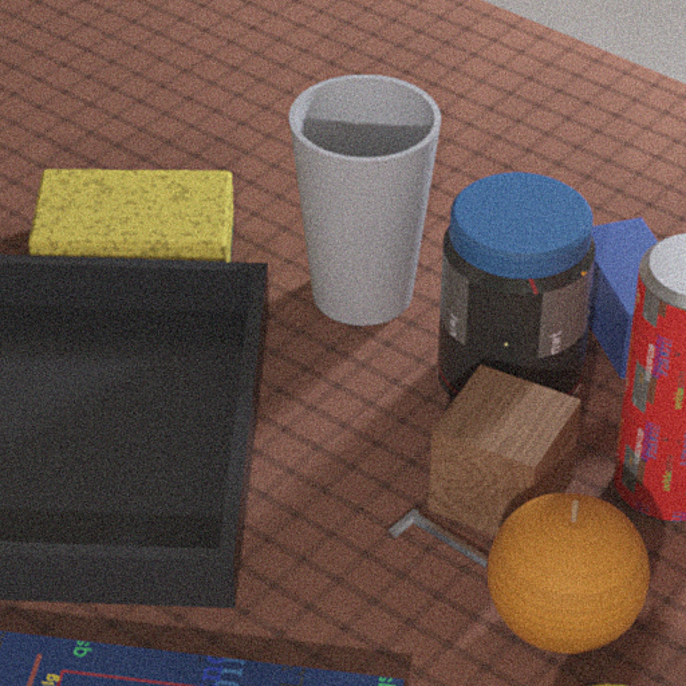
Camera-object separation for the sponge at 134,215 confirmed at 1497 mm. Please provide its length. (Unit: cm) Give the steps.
Depth ≈ 149.7 cm (as stated)
Edges: (34, 214), (232, 215)
Span in the image = √((232 − 34)² + (215 − 214)²) = 198 px
Focal length ≈ 2140 px
Physical span = depth × span in the image / focal length = 149.7 × 198 / 2140 = 13.9 cm
